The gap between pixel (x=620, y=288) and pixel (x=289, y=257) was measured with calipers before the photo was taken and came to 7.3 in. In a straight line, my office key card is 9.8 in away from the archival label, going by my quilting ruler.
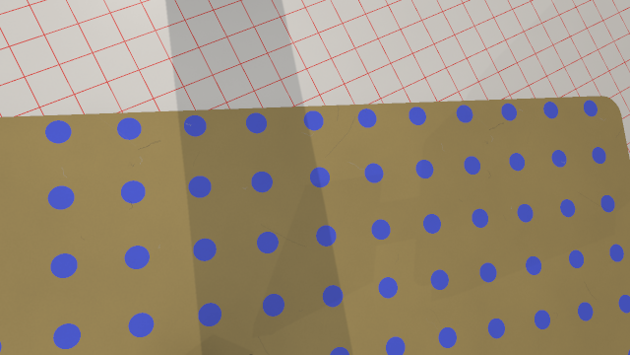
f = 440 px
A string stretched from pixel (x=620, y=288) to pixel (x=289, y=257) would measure 7.3 in.
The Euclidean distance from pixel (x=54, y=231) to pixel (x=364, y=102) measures 5.9 in.
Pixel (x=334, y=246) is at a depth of 8 in.
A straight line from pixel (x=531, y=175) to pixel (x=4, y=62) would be 10 in long.
